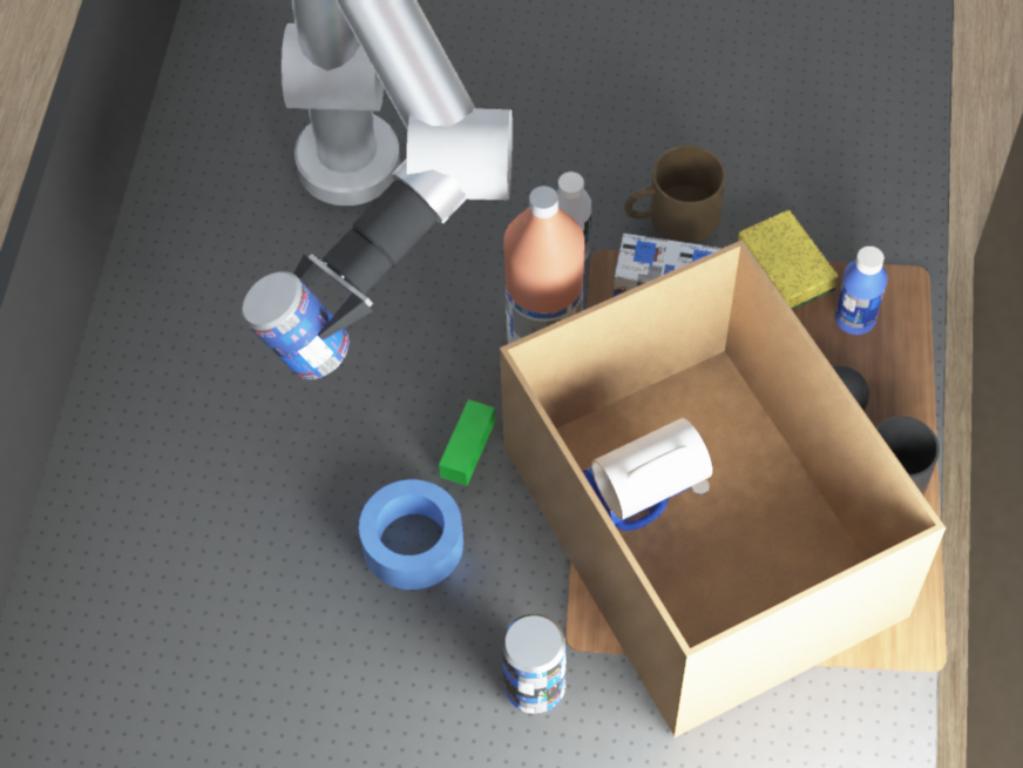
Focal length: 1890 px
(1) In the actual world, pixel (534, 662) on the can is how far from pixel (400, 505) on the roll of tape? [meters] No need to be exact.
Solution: about 0.3 metres
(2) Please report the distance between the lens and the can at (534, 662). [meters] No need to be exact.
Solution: about 1.9 metres
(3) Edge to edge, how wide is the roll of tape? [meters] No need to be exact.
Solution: about 0.1 metres
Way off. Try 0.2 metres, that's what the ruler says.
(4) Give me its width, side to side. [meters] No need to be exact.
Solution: 0.2 metres
